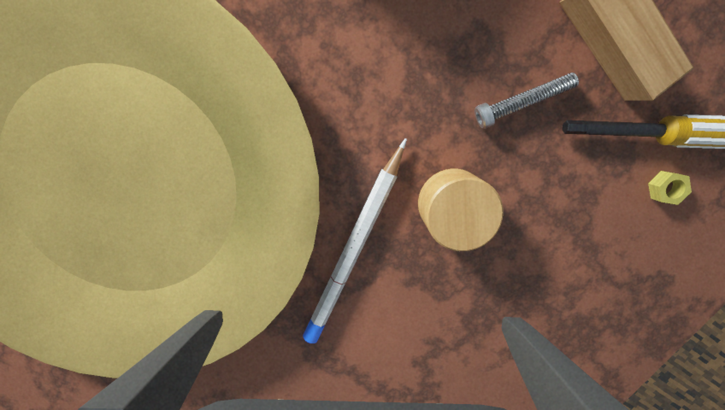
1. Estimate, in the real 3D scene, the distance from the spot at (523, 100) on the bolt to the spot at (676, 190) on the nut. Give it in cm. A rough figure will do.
11 centimeters
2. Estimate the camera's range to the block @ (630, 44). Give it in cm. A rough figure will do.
I'd say 17 centimeters.
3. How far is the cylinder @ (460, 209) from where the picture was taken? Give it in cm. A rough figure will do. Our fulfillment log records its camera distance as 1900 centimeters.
It looks closer to 19 centimeters, so I'd double-check that 1900 centimeters.
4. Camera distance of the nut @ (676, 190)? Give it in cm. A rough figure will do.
I'd estimate 21 centimeters.
